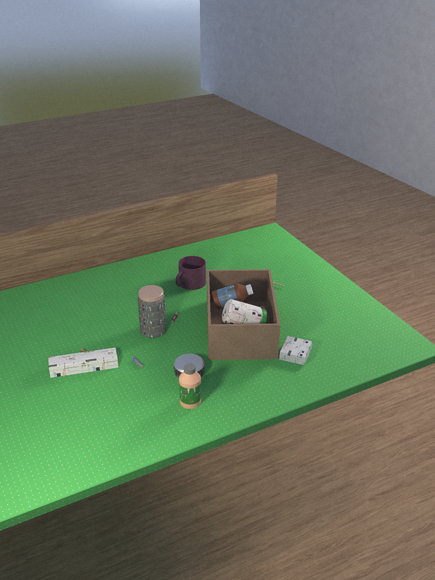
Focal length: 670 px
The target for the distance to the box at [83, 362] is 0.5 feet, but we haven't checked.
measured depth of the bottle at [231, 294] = 6.5 feet
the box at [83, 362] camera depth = 6.1 feet
